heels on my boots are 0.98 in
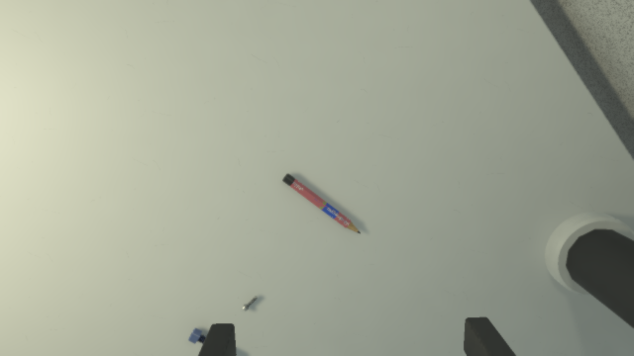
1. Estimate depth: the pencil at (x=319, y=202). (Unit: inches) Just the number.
17.1
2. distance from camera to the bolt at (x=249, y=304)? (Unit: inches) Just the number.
18.3
